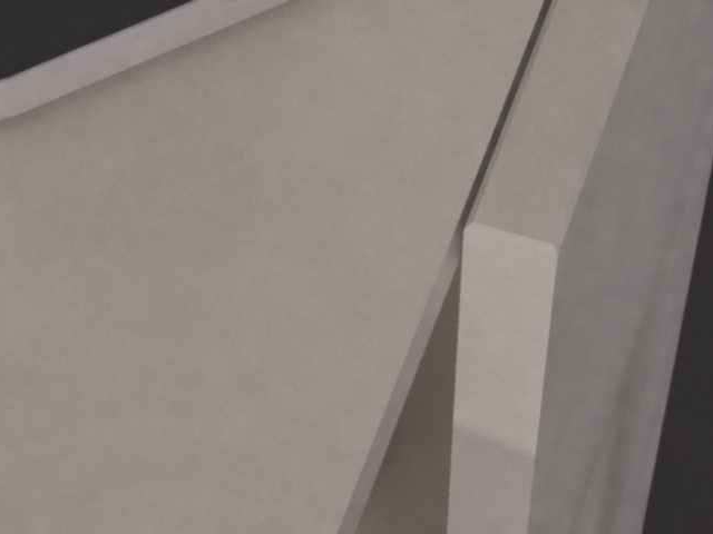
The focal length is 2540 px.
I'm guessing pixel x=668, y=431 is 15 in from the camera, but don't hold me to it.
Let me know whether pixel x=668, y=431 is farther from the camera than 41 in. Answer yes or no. No.
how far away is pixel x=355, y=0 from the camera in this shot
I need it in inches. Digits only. 15.3
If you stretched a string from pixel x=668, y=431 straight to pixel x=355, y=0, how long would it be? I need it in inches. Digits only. 18.8
